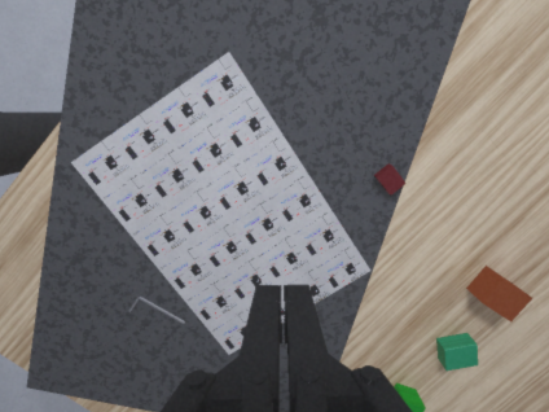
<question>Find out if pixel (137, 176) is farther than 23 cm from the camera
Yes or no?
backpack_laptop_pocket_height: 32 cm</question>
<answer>yes</answer>
